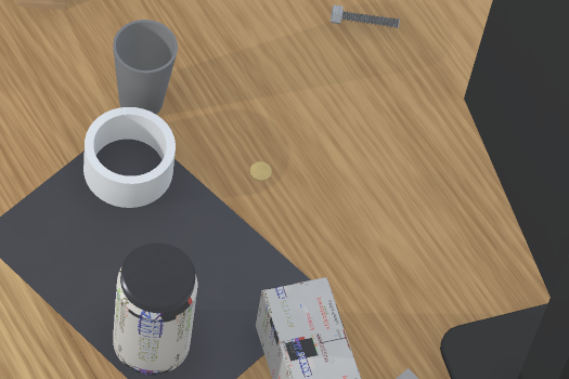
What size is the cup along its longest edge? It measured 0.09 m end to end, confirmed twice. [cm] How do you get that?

Real span ≈ 9.0 cm (given)
No estimate is needed, so the answer is 9.0 cm.
